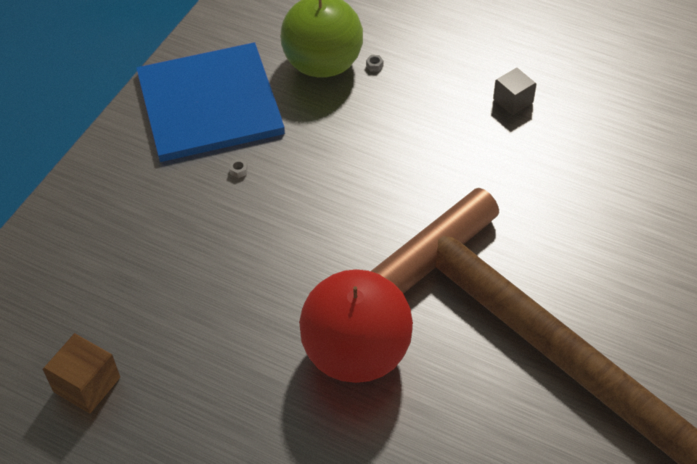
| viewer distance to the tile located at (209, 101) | 90.3 cm |
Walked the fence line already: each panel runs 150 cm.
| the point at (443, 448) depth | 72.4 cm |
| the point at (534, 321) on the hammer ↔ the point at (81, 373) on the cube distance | 30.1 cm |
